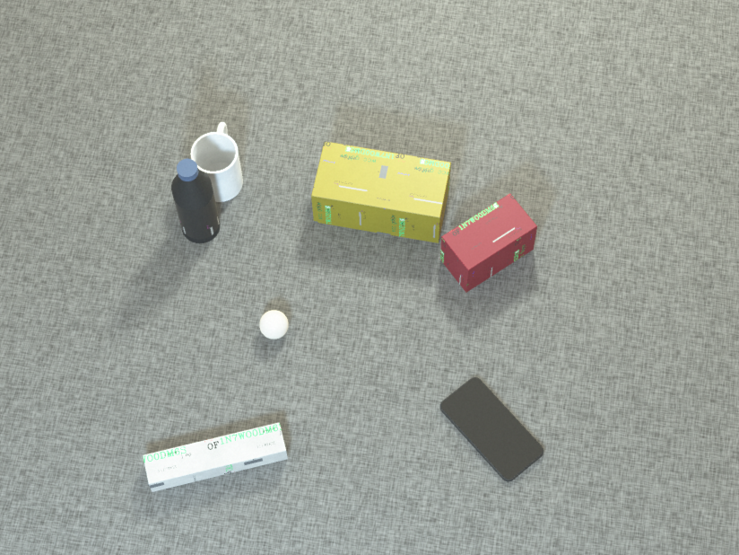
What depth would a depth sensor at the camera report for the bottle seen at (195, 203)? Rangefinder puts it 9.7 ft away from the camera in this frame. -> Relative to the camera, the bottle seen at (195, 203) sits at a depth of 9.7 ft.
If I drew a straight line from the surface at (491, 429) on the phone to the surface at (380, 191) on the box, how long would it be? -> The 3D distance between the surface at (491, 429) on the phone and the surface at (380, 191) on the box comes to 1.6 ft.
